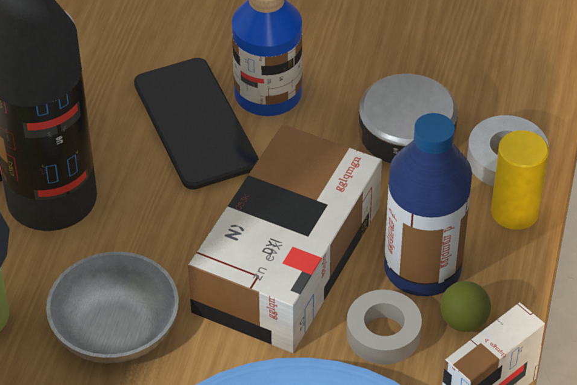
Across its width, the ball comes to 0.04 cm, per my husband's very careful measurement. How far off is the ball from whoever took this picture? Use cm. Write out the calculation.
0.04 cm can't be right, so I'll go by the picture.
Actual size: about 3.9 cm
Edge pixels: (440, 306), (490, 306)
Size in pixels = 490 - 440 = 50 px
Focal length: about 1790 px
Distance from the camera = focal length * actual size / size in pixels = 1790 * 3.9 / 50 = 139.6 cm
